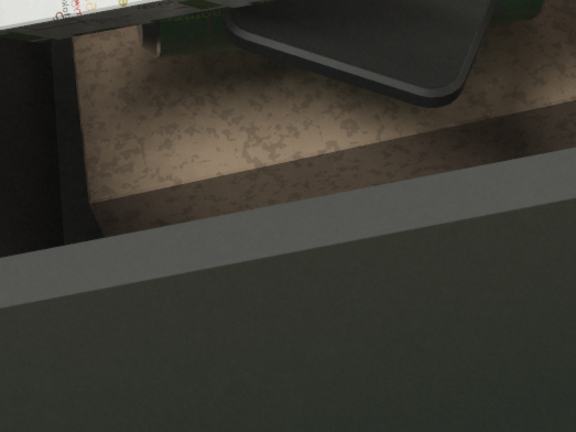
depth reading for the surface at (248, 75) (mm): 503
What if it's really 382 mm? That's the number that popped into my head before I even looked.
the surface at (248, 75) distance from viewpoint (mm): 503
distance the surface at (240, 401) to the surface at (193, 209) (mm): 160
